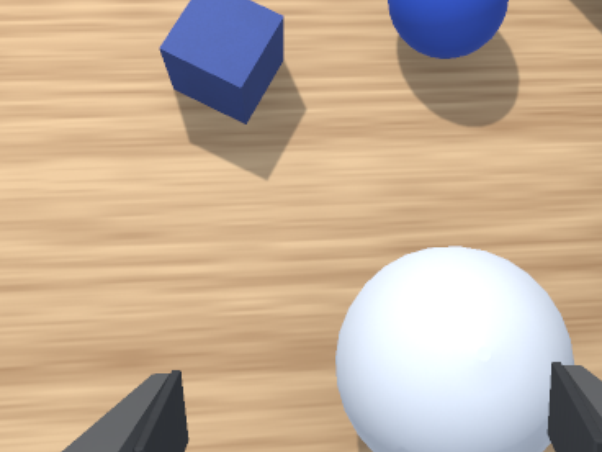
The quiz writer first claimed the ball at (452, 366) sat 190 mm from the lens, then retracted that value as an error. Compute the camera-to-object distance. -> 163 mm.
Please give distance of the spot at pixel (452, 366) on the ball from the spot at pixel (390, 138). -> 108 mm.
